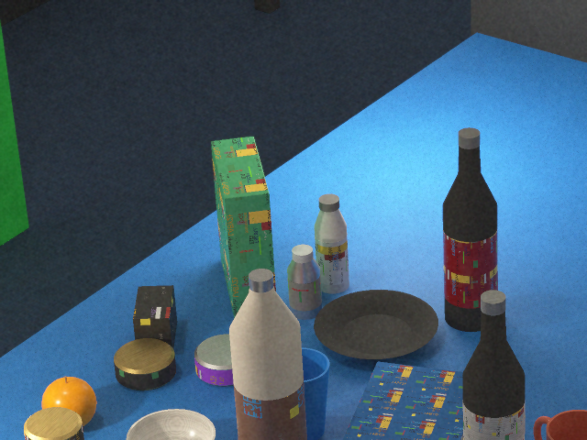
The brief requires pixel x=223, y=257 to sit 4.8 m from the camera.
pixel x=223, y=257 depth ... 3.1 m
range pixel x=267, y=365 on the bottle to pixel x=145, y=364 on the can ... 0.4 m
